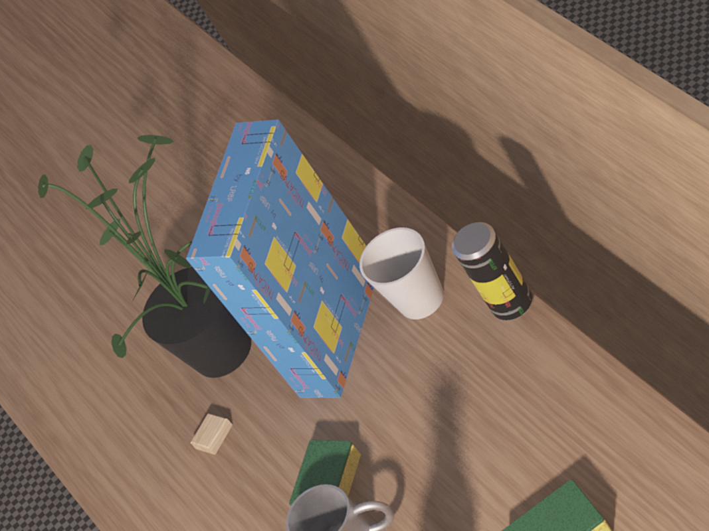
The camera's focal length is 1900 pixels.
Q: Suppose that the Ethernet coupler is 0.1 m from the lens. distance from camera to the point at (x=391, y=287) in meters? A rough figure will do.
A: Depth: 2.3 m.
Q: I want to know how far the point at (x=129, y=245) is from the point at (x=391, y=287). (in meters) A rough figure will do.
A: Close to 0.3 m.
